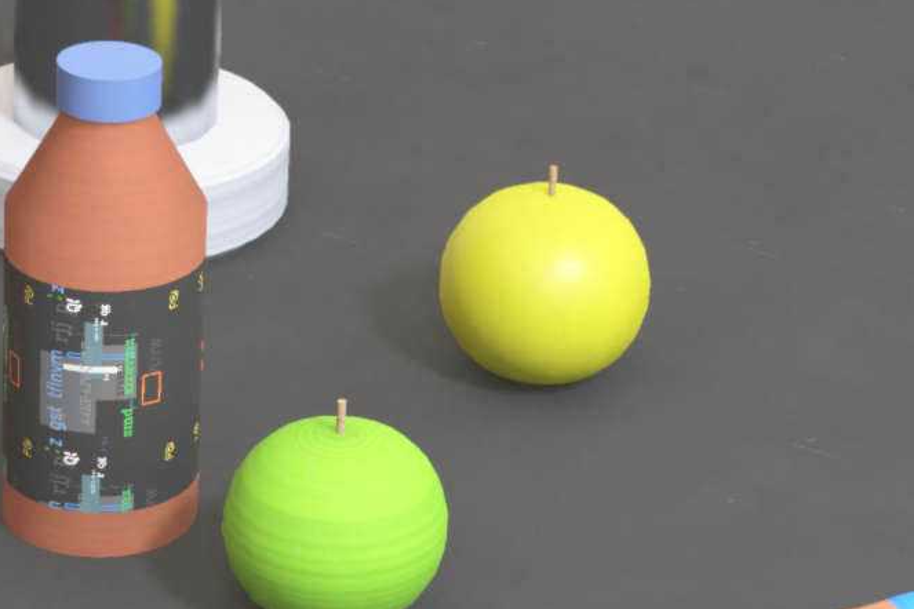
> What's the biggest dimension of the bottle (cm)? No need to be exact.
15
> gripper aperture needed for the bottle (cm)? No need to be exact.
6
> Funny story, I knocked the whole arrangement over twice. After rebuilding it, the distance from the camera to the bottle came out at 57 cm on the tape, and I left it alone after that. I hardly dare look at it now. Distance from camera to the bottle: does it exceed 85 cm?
No
